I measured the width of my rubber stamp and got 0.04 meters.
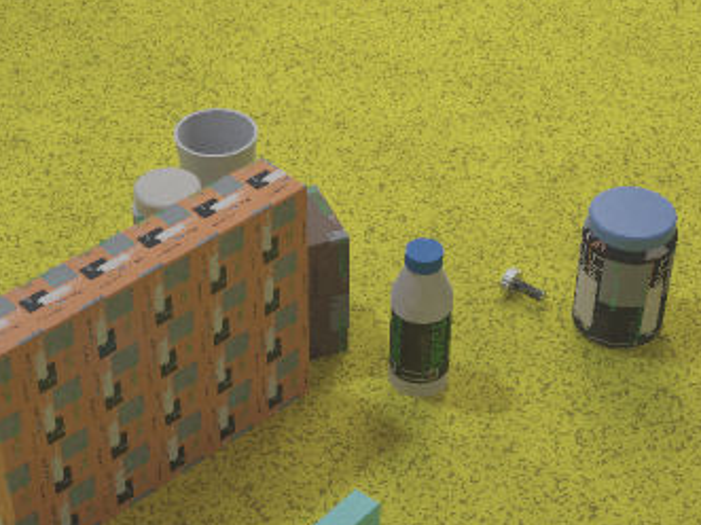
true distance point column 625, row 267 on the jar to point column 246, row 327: 0.32 meters.
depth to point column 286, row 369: 1.3 meters.
